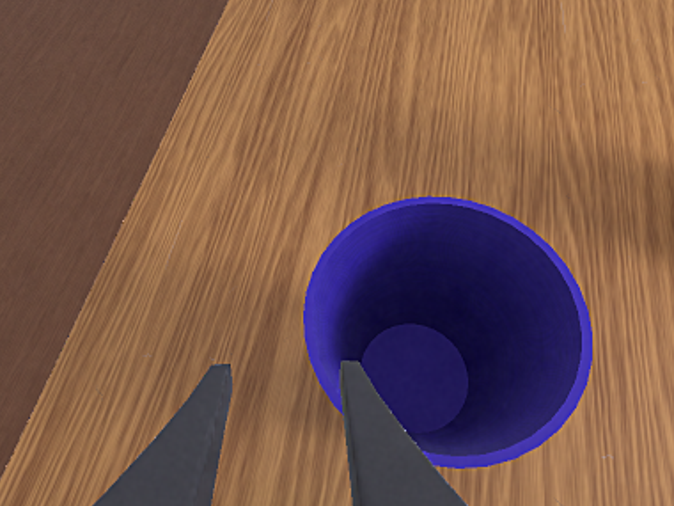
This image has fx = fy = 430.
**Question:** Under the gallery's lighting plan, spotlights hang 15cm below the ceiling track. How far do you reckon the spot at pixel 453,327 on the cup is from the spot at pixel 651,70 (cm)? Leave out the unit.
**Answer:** 25.6

